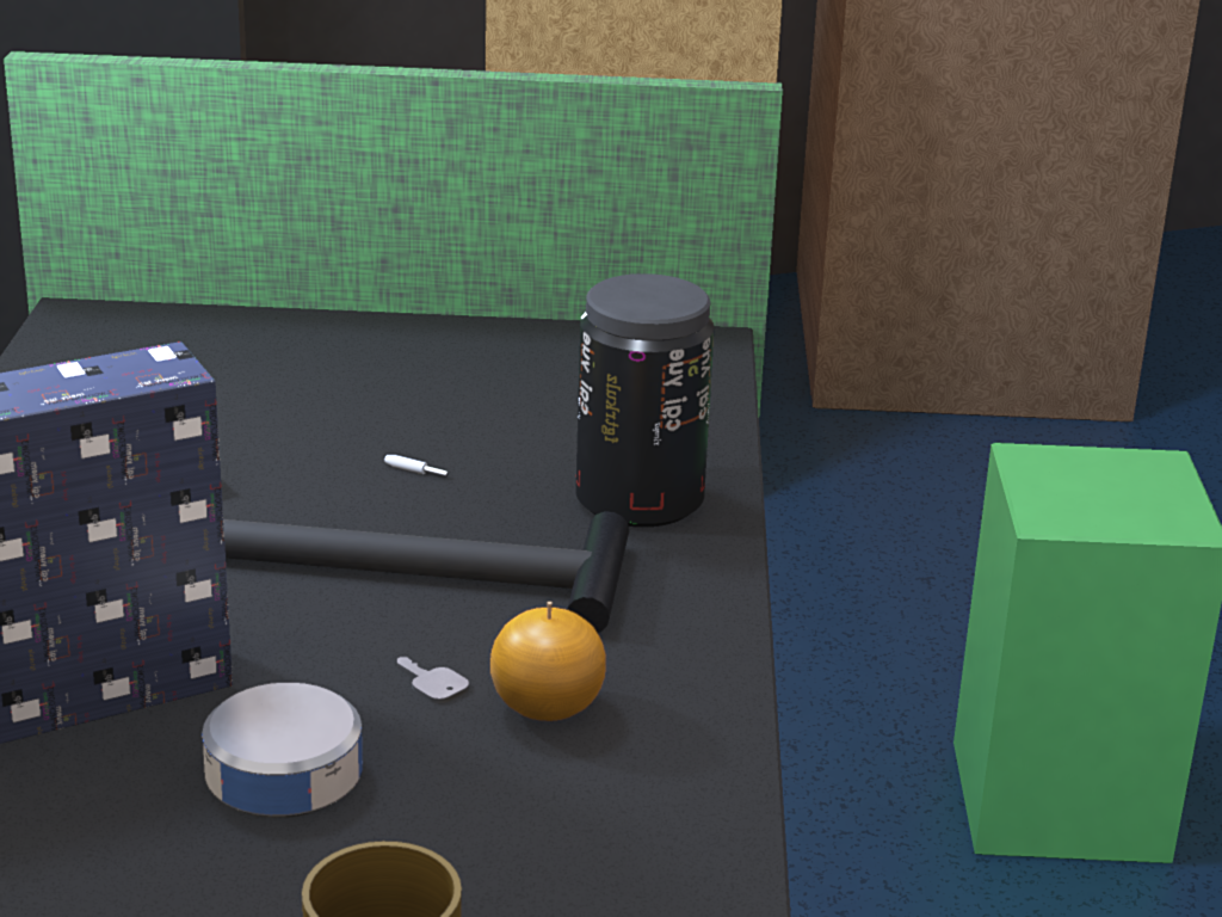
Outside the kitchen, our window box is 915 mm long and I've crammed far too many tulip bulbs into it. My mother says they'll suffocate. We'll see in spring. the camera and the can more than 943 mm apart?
yes
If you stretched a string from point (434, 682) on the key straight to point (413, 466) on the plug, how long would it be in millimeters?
271
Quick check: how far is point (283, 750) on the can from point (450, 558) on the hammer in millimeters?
247
